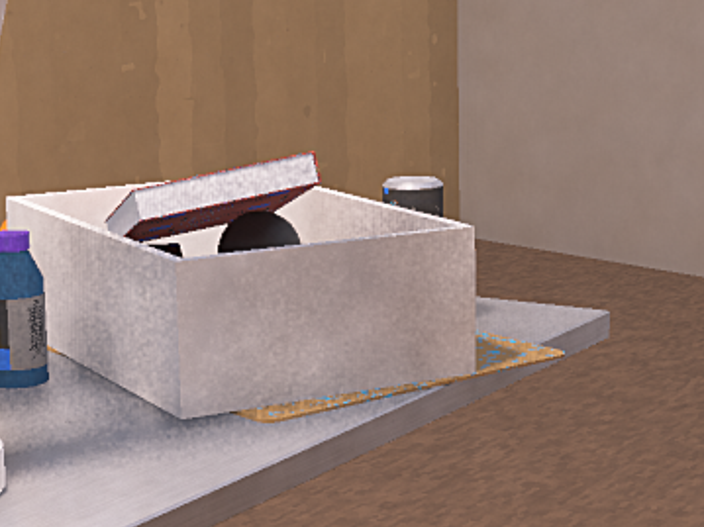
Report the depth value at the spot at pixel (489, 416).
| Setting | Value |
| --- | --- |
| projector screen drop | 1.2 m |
Somewhere near 4.03 m.
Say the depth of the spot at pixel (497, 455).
Roughly 3.75 m from the viewpoint.
